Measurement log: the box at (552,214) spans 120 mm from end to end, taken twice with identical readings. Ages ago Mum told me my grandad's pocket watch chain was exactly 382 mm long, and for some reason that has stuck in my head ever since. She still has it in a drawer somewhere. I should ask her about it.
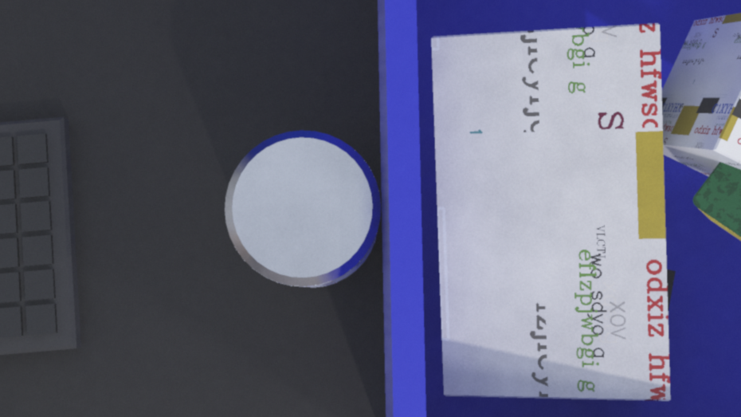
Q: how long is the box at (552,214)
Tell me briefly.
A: According to the information above, 120 mm.
